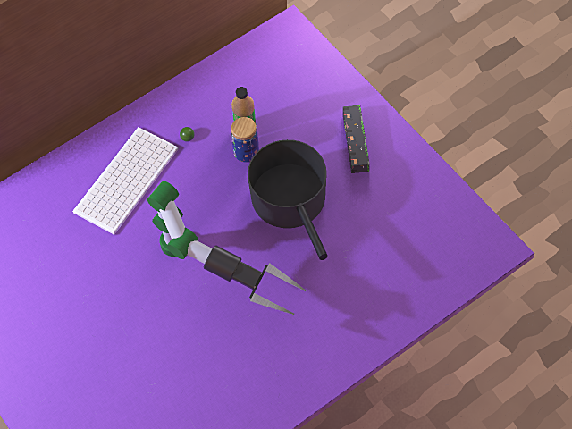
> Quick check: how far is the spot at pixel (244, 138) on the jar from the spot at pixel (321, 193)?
0.8 feet
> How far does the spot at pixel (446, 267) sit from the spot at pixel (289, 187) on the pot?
1.5 feet
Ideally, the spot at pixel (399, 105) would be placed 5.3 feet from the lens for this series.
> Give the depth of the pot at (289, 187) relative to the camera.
10 feet
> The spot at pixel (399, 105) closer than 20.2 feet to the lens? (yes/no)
yes
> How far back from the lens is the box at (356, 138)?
10.1 feet
